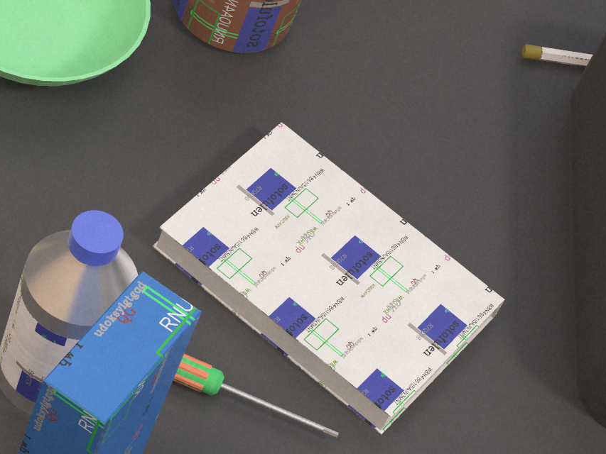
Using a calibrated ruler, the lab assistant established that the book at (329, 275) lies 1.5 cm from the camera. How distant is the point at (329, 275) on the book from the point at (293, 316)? Around 0.04 m.
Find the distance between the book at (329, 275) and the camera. That 1.5 cm doesn't fit this picture. I'd estimate 1.51 m.
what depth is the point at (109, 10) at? That's 1.6 m.
